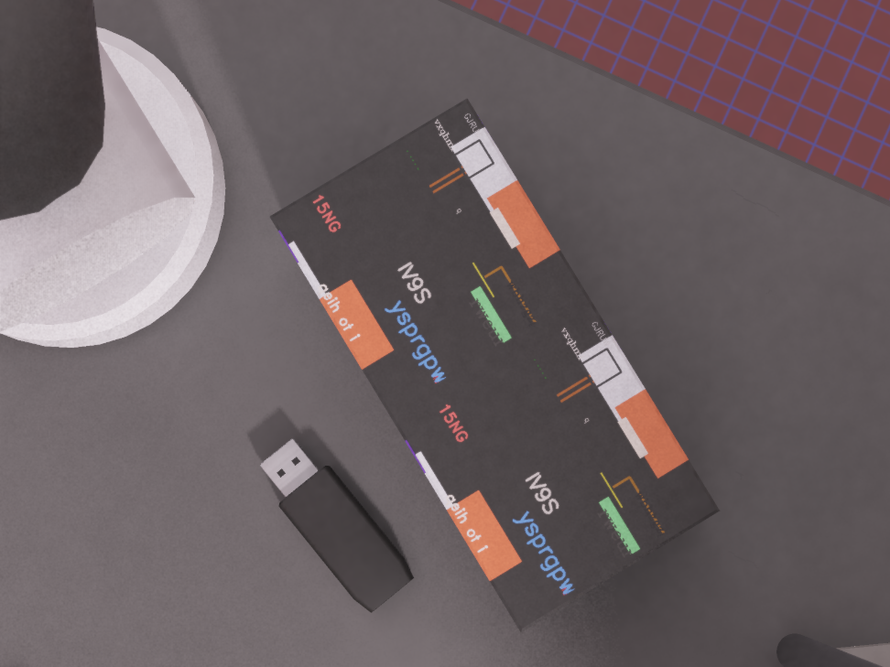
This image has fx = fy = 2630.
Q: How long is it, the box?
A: About 124 millimeters.
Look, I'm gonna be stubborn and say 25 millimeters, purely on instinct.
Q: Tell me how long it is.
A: About 124 millimeters.
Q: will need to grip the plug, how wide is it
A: About 18 millimeters.
